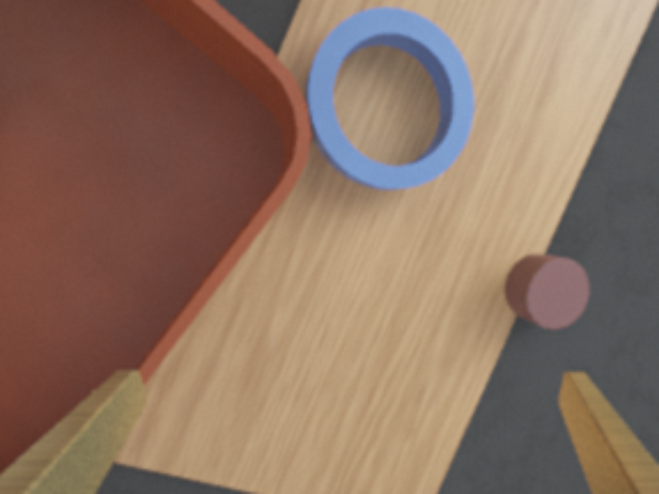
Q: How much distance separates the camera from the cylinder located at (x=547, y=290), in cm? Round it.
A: 31
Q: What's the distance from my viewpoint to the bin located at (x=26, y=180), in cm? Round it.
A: 30
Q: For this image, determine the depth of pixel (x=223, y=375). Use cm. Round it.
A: 32
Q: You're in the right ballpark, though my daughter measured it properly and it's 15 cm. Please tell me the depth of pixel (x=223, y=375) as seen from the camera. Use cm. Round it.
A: 15
